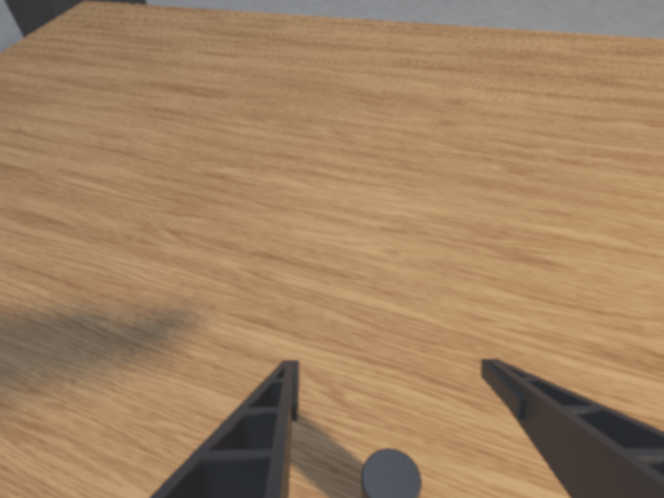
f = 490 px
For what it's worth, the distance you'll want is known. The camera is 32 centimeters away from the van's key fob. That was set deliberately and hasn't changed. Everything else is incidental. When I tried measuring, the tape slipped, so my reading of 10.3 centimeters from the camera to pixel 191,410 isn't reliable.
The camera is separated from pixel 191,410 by 33.9 centimeters.
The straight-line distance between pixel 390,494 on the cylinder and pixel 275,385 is 12.7 centimeters.
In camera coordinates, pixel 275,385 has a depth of 14.6 centimeters.
